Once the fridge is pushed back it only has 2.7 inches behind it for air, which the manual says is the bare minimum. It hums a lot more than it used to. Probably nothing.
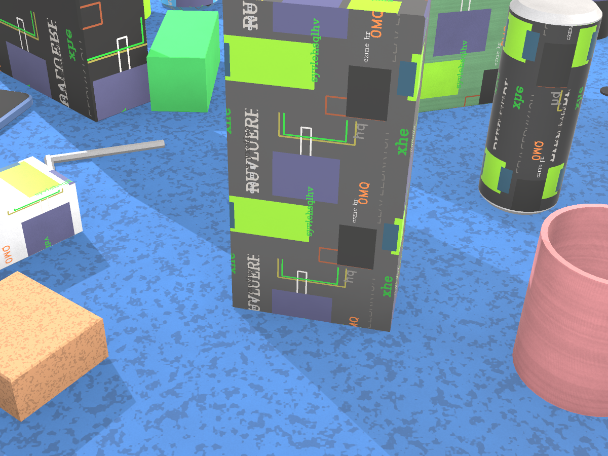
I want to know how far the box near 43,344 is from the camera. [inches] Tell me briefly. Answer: About 14.4 inches.
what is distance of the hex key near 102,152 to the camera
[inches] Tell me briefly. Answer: It's 22.3 inches away.
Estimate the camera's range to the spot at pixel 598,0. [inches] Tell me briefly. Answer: About 30.3 inches from the camera.
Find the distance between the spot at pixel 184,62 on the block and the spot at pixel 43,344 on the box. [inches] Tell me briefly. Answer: Close to 12 inches.
